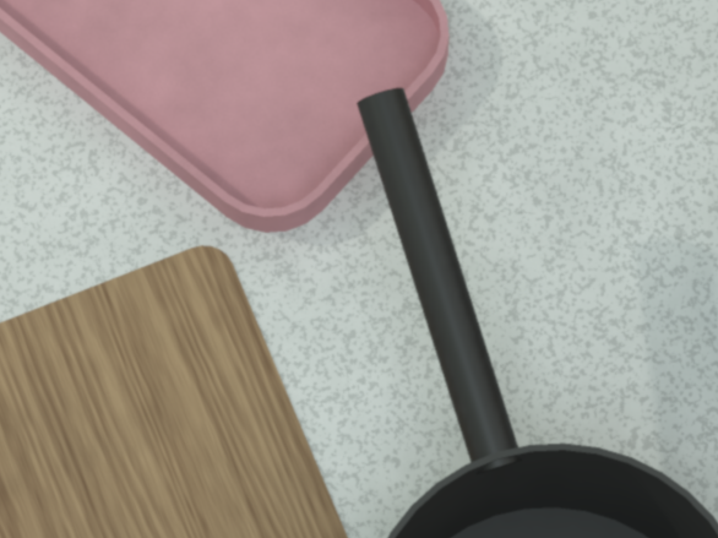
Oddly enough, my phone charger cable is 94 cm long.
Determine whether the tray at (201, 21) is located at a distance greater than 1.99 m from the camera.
no
